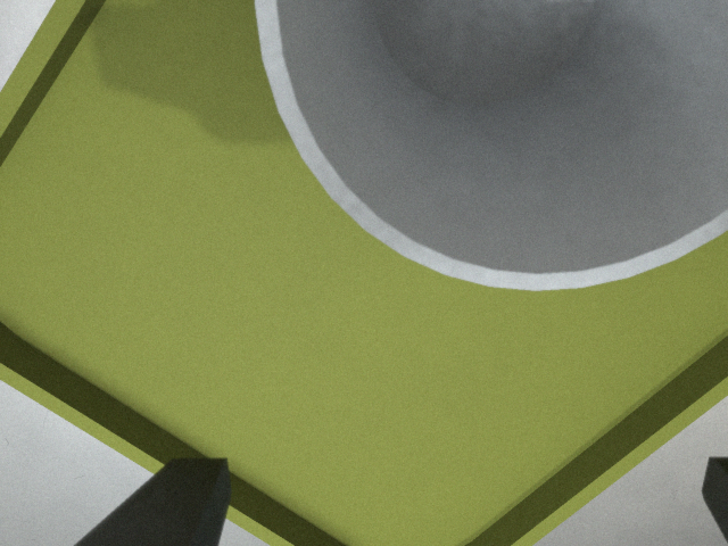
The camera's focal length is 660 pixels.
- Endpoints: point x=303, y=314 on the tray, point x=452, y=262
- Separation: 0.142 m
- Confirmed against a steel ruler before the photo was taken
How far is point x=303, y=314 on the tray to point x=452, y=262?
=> 0.142 m.
